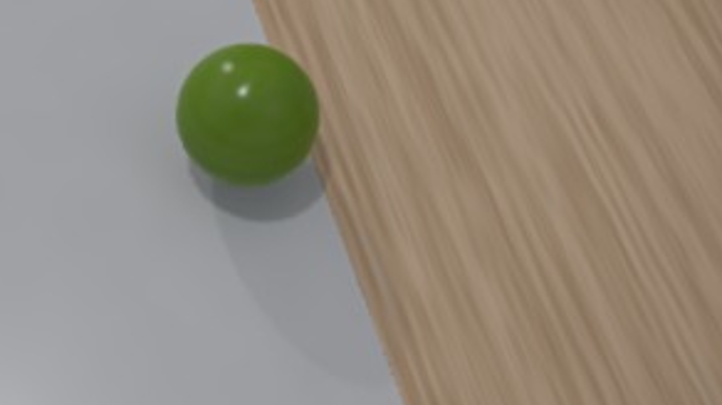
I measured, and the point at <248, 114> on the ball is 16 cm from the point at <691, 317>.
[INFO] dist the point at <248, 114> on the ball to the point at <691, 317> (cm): 16
